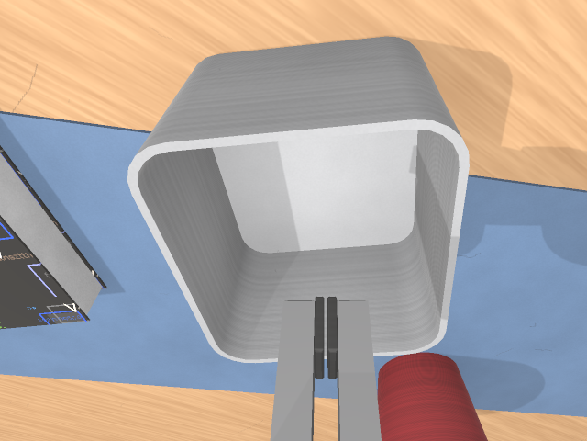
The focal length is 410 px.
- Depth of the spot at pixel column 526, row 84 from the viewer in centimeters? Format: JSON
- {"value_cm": 14.7}
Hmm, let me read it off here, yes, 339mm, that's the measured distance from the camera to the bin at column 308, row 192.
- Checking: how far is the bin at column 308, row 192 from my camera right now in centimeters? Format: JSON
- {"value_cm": 33.9}
